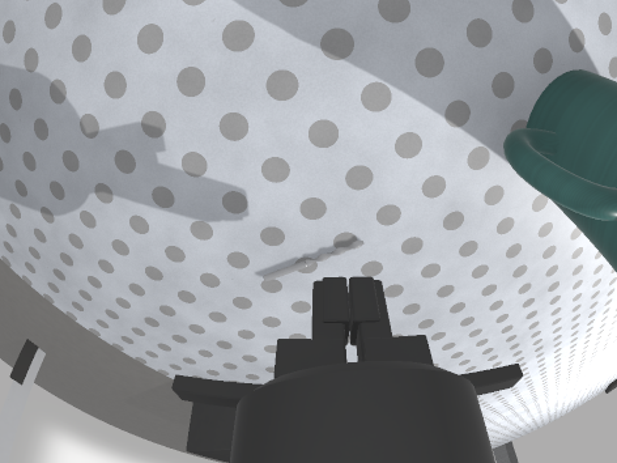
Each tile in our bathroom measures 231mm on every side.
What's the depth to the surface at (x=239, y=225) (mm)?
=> approx. 143 mm
